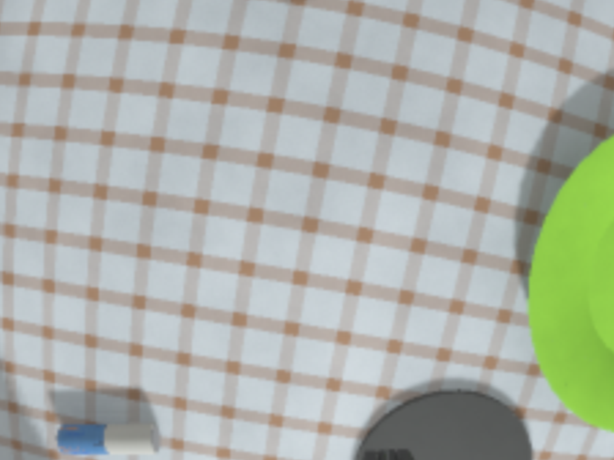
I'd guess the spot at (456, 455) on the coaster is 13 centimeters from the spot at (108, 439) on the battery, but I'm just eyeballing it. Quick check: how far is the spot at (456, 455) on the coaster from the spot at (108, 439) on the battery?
It comes to 16.3 centimeters.

